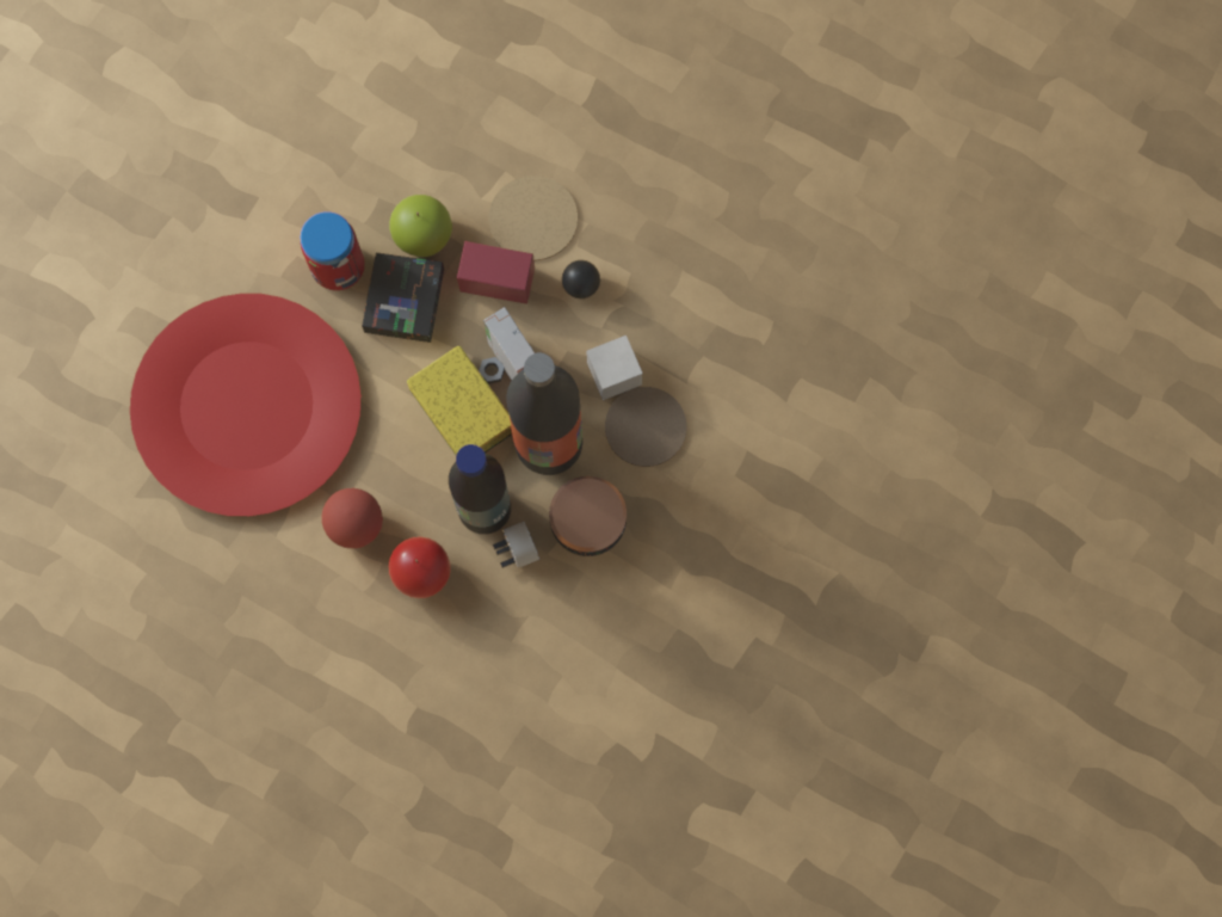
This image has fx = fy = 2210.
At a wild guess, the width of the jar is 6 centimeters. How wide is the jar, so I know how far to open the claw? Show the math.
Distance ≈ 241.7 cm
Endpoints: (305, 261), (358, 241)
Size in the image = √((358 - 305)² + (261 - 241)²) = 57 px
True size = distance · size in the image / focal length = 241.7 · 57 / 2210 = 6.2 cm
